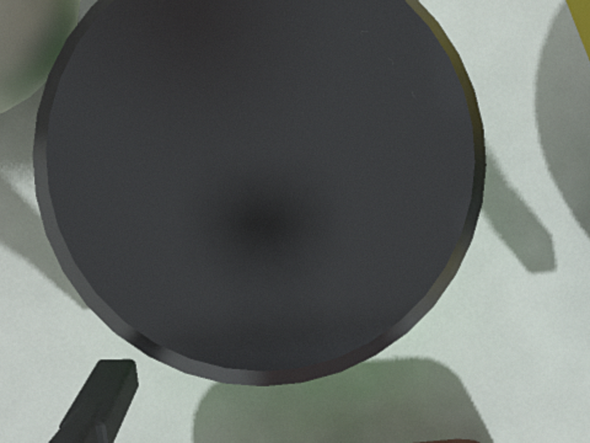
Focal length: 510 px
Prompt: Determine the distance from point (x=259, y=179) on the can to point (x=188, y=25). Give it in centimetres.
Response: 3

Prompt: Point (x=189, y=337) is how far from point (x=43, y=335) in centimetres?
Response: 5.4

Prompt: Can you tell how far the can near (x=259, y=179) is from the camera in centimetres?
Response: 9.1

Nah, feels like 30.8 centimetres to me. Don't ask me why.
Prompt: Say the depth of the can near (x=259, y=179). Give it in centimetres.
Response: 9.1

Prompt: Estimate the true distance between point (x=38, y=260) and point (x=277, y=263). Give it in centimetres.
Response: 6.7

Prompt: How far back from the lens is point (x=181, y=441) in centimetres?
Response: 12.5

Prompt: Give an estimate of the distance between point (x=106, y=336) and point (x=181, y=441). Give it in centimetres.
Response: 3.2

